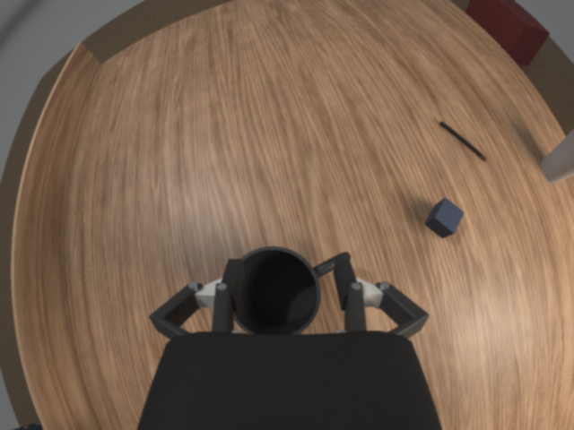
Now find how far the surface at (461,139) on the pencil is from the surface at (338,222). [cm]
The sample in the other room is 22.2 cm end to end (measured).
22.8
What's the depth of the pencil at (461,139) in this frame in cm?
27.7
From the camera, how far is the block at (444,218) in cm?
23
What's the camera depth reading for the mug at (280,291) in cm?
25.8
